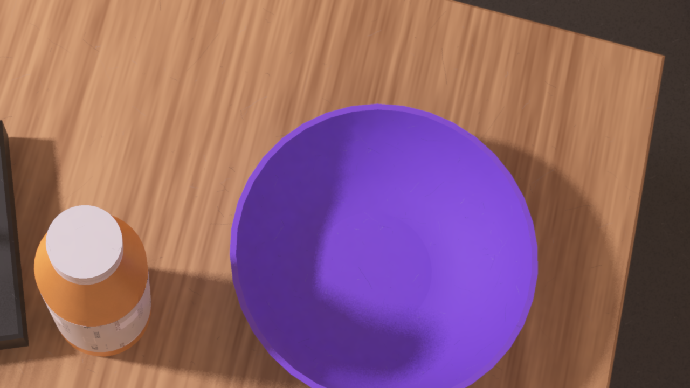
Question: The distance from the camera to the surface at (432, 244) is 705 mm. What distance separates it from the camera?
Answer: 705 mm

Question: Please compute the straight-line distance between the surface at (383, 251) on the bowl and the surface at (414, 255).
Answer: 16 mm

